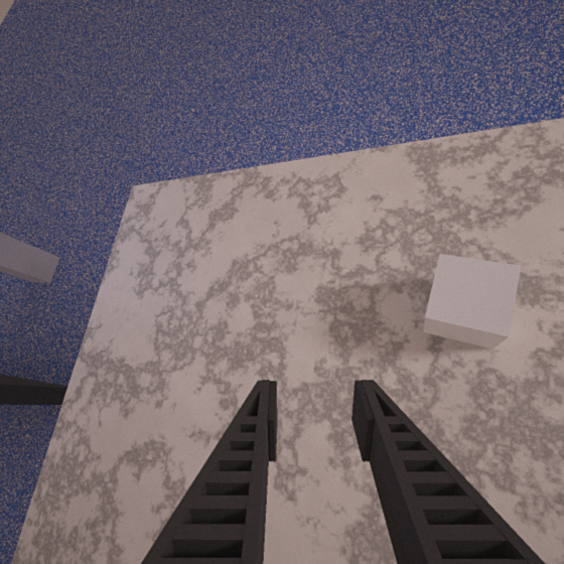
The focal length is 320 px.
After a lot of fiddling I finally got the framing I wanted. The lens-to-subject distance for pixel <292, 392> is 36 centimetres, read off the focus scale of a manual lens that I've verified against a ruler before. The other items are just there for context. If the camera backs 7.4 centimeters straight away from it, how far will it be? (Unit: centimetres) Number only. 43.4
